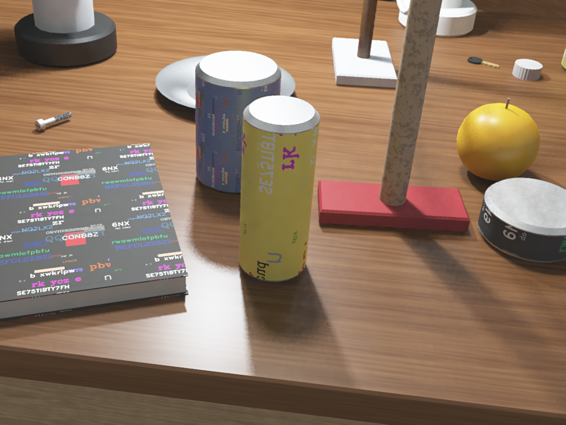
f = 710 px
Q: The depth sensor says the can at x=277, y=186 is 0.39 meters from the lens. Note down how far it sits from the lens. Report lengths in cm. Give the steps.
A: Distance = 39.0 cm, as given
No estimate is needed, so the answer is 39.0 cm.
